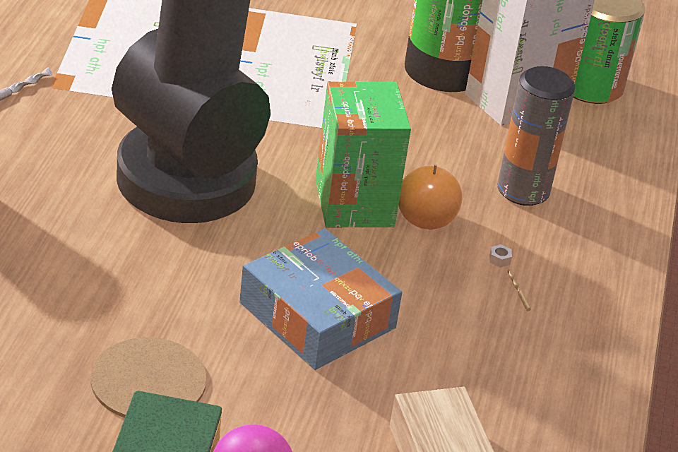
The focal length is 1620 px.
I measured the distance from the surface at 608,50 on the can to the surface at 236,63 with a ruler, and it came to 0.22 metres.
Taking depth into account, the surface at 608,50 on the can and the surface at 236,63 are 0.22 metres apart.
